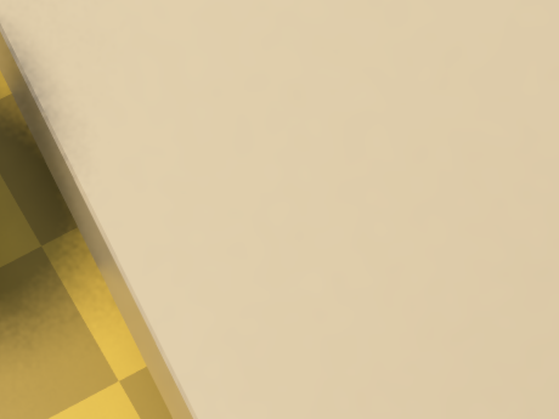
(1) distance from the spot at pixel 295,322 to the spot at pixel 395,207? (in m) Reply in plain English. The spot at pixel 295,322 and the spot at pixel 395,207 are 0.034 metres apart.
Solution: Straight-line distance, the spot at pixel 295,322 to the spot at pixel 395,207: 0.034 metres.
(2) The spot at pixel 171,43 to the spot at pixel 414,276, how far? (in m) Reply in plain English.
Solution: Between the spot at pixel 171,43 and the spot at pixel 414,276, the distance is 0.075 metres.
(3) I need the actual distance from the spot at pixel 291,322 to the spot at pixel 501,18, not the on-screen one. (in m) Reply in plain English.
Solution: As the crow flies, the spot at pixel 291,322 to the spot at pixel 501,18 is 0.085 metres.
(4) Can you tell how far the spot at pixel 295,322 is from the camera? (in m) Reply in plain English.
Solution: The spot at pixel 295,322 has a depth from the camera of 0.519 metres.
